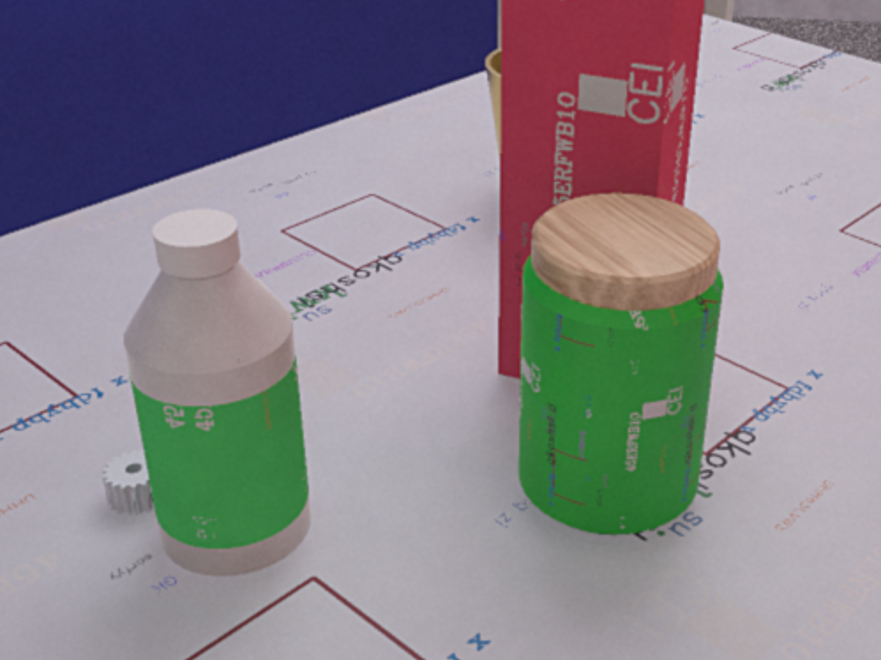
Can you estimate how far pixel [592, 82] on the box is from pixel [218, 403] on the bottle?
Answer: approximately 21 cm
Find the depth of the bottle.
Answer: approximately 43.8 cm
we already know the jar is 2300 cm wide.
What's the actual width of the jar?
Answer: That 2300 cm doesn't fit this picture. I'd estimate 7.8 cm.
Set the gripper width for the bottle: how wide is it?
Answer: approximately 6 cm
